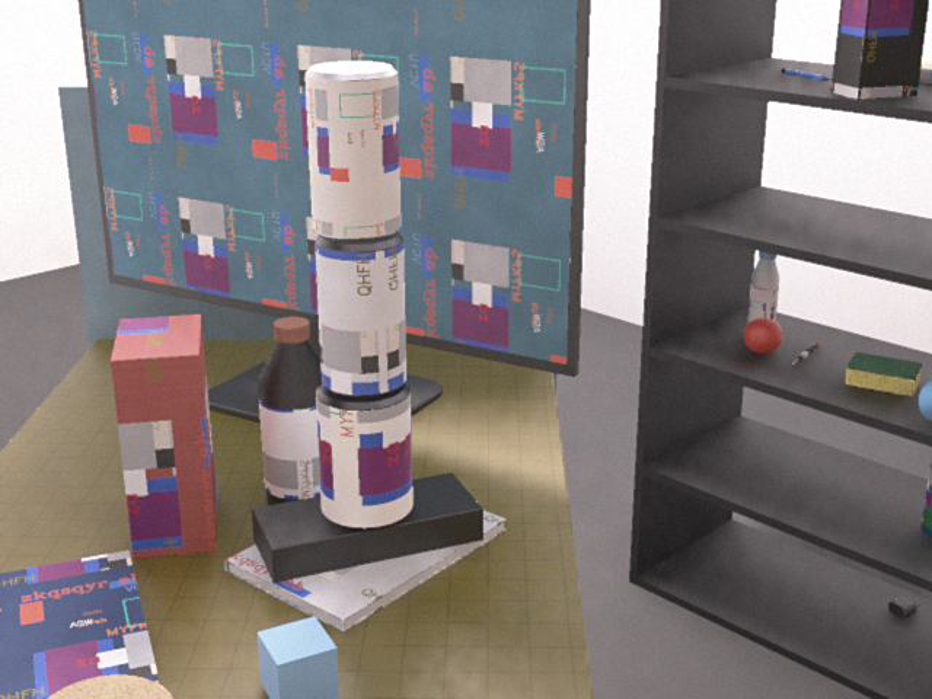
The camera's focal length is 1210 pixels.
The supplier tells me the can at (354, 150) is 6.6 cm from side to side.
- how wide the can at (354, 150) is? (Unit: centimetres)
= 6.6
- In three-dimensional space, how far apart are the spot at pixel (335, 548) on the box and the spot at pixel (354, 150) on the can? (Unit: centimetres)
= 32.4
